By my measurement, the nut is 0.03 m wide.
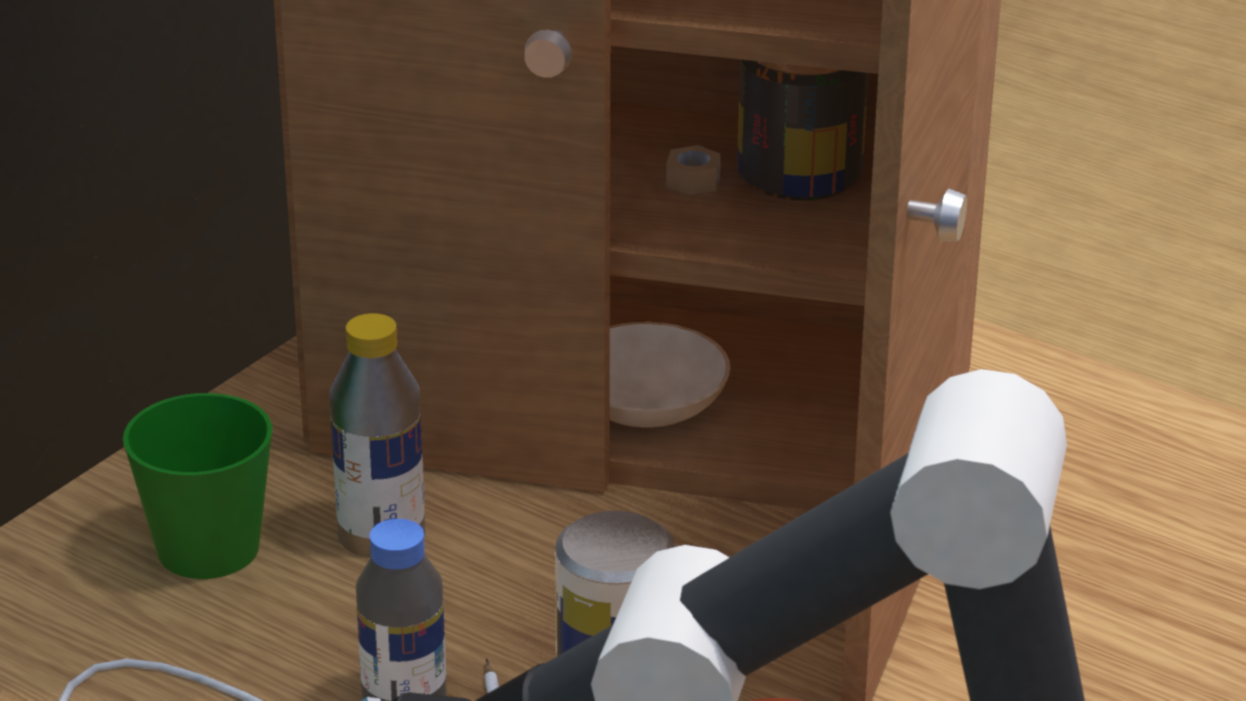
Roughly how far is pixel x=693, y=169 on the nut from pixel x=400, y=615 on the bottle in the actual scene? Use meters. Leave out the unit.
0.34
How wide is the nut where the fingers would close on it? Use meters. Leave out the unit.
0.03
